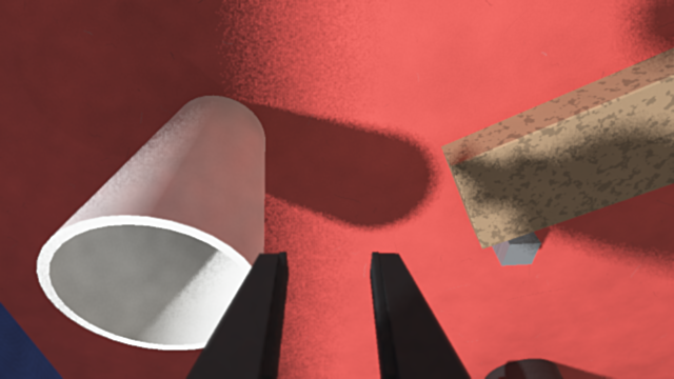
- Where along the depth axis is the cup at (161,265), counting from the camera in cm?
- 15.5 centimetres, roughly.
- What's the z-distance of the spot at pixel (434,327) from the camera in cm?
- It's roughly 7.5 centimetres from the lens.
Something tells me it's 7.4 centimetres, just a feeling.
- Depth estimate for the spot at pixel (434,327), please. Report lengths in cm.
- The camera is 7.5 centimetres from the spot at pixel (434,327).
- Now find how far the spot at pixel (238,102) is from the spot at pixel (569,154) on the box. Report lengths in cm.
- Roughly 16.8 centimetres in a straight line.
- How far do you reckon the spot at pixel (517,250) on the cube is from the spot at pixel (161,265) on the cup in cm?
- I get 20.1 centimetres.
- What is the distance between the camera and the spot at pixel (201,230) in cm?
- Looks like 10.2 centimetres.
